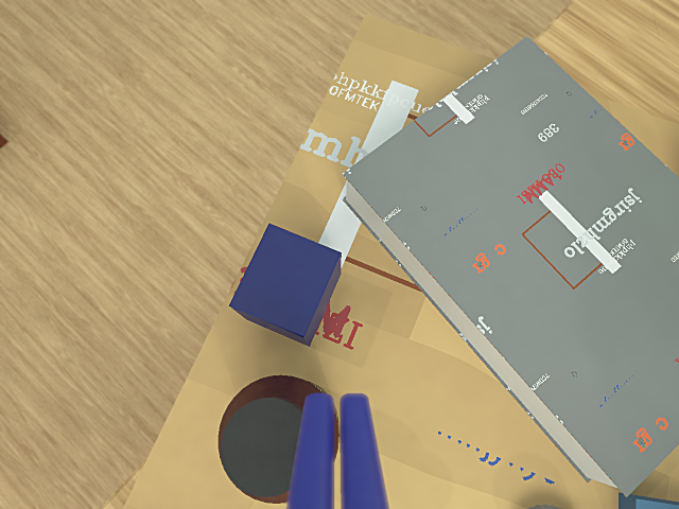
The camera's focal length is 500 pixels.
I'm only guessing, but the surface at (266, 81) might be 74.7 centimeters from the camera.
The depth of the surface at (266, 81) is 131.4 centimeters.
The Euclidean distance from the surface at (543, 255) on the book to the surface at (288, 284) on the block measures 12.7 centimeters.
